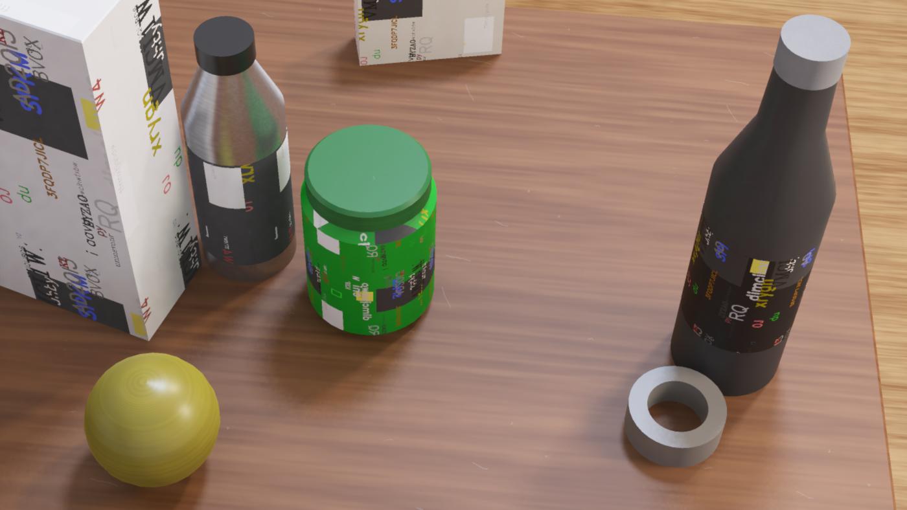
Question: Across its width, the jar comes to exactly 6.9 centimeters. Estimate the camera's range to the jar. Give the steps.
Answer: Physical span = 6.9 cm (your figure)
Edge pixels: (303, 229), (435, 229)
Apparent span = 435 - 303 = 132 px
Focal length ≈ 1460 px
Distance from the camera = focal length * physical span / apparent span = 1460 * 6.9 / 132 = 76.3 cm
